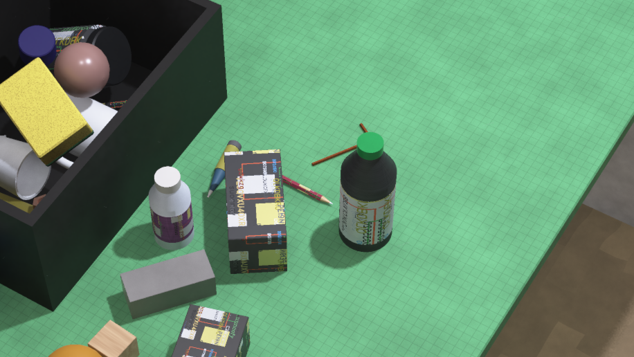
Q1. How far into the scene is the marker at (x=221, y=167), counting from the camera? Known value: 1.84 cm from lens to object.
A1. That 1.84 cm doesn't fit this picture. I'd estimate 1.84 metres.

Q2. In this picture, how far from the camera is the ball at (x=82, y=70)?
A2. 1.77 metres

